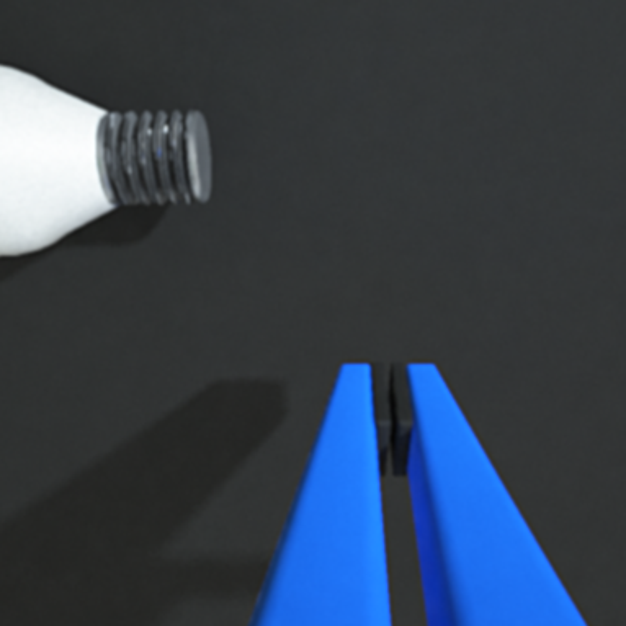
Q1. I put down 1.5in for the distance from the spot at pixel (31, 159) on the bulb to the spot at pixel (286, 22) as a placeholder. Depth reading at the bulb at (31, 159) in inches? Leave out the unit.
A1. 3.4

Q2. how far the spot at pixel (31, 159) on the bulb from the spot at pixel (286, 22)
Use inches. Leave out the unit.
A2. 1.7

